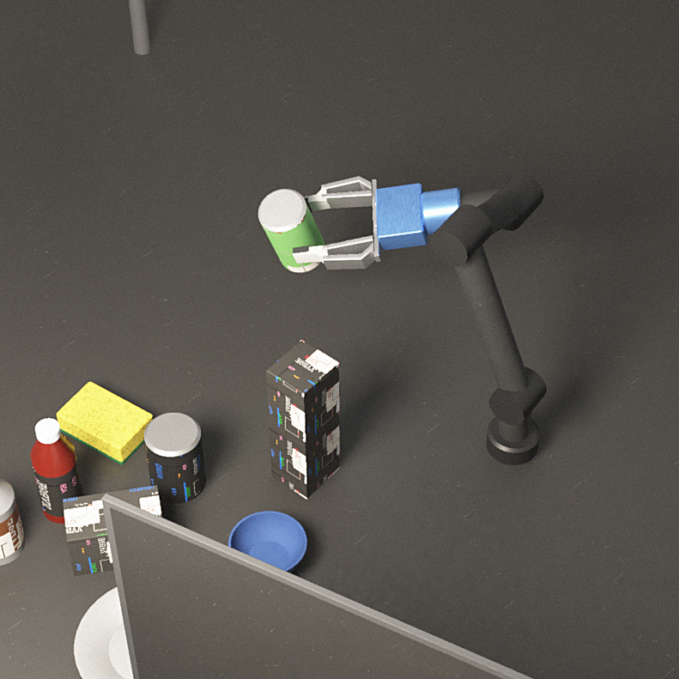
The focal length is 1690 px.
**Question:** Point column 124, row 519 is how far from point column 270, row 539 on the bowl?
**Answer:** 1.8 feet.

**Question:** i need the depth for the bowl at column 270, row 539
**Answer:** 7.2 feet.

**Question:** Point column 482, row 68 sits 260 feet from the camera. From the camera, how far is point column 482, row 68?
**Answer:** About 9.4 feet, going by the photo. Is 260 feet a typo?

